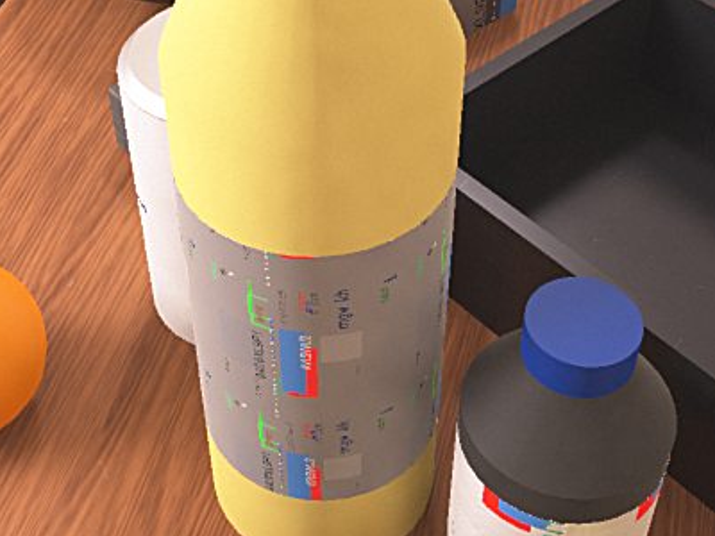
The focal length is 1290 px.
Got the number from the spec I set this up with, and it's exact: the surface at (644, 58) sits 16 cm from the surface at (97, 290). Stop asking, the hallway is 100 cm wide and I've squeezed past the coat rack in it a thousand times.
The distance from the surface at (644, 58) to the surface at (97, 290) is 16 cm.
